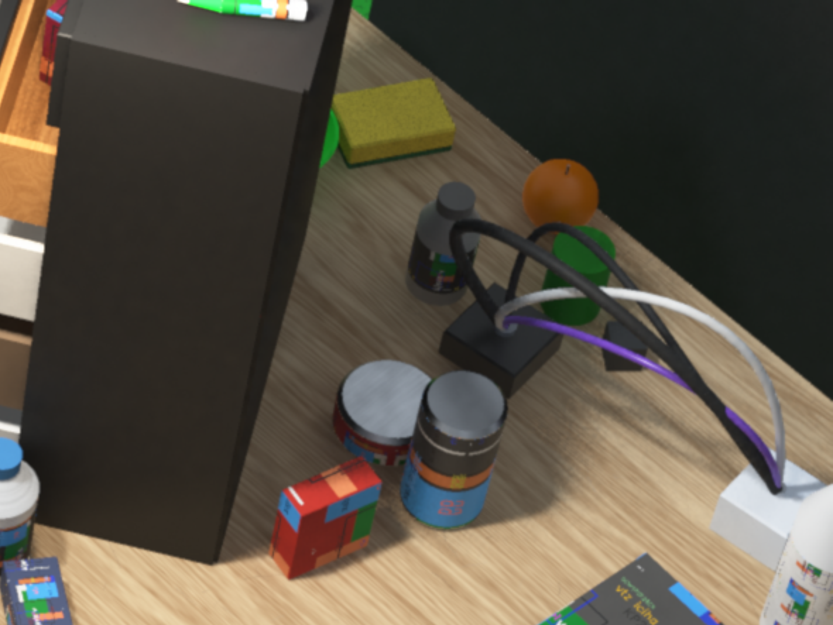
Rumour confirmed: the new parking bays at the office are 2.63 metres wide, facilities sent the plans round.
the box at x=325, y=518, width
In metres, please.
0.09
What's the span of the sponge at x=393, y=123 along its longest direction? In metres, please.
0.09
